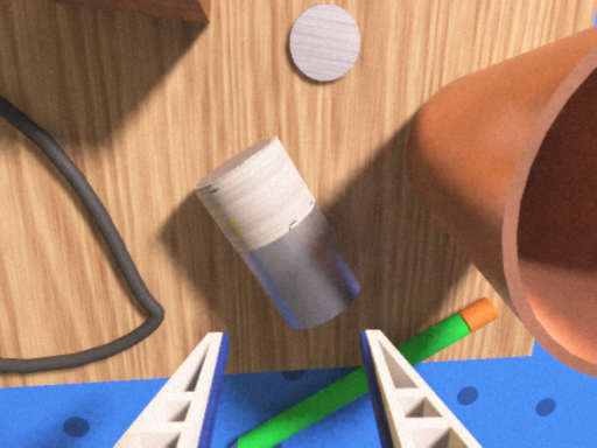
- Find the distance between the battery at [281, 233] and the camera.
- It's 14.1 cm away.
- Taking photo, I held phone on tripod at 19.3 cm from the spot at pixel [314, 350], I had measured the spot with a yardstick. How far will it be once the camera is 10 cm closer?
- That would be 9.3 cm.
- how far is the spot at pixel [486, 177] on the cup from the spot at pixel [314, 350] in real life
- It comes to 12.2 cm.
